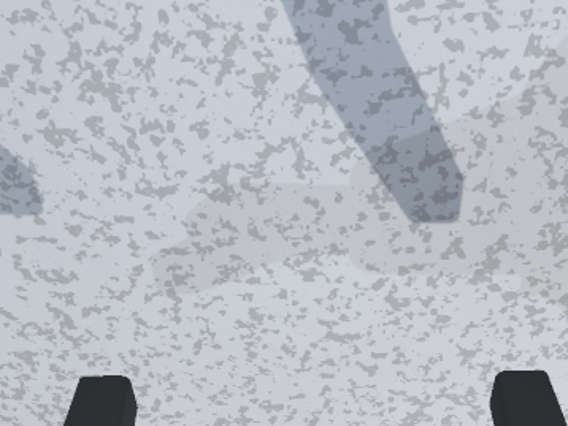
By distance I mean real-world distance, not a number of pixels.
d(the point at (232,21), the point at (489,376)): 10 cm.
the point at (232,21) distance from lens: 12.8 cm.
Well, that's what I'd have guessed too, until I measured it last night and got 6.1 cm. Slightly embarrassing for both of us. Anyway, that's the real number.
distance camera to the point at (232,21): 6.1 cm.
